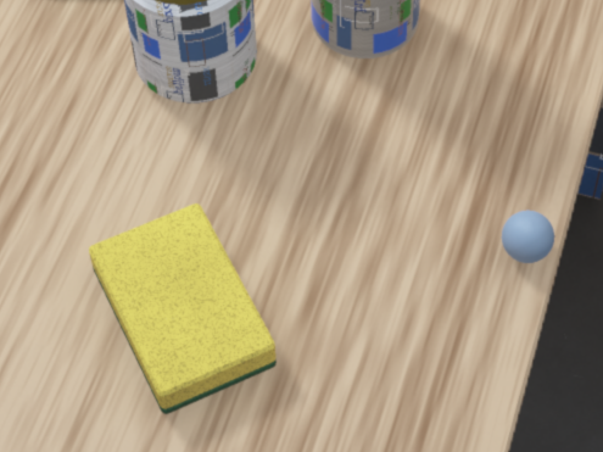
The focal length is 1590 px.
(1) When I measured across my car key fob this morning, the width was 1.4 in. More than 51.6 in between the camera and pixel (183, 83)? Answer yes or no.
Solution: no
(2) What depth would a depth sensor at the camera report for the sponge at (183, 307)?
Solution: I'd estimate 37.2 in.
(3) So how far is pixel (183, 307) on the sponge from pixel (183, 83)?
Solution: Straight line: 6.6 in.
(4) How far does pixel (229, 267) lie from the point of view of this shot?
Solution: About 37.8 in.
